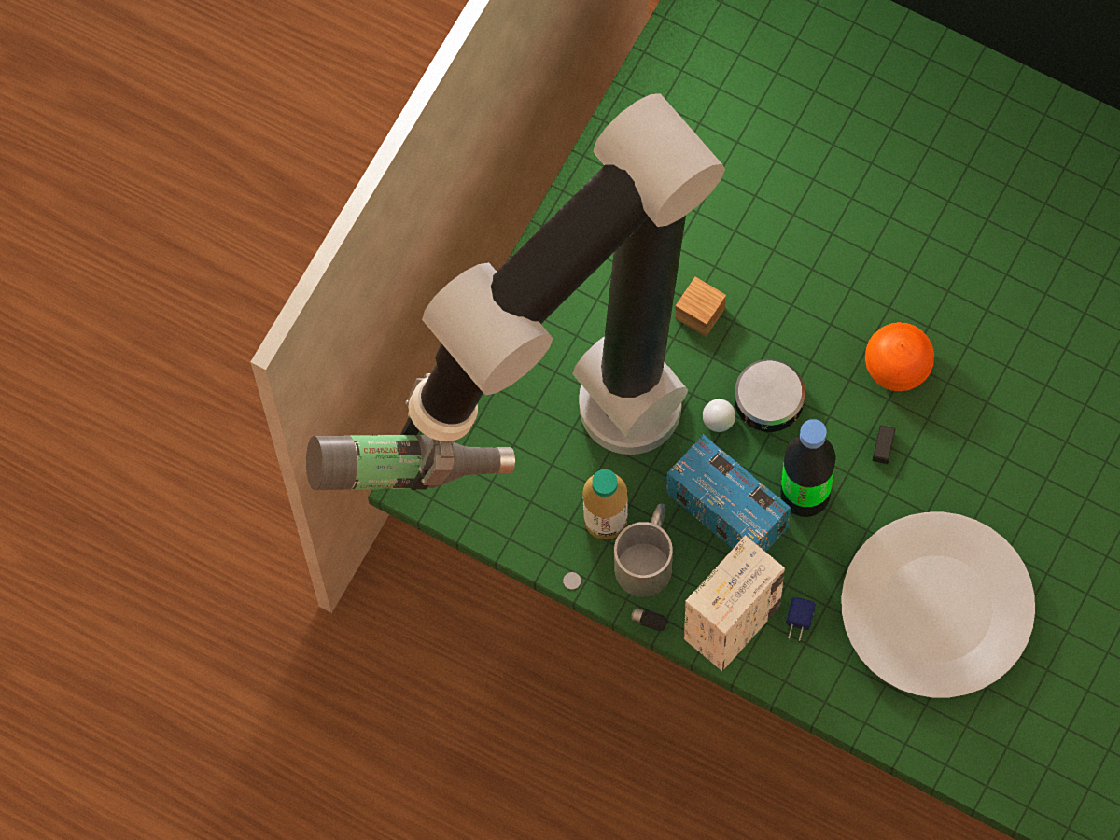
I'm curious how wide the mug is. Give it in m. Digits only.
0.07
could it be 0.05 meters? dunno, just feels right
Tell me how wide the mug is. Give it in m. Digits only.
0.07
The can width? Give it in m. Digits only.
0.08
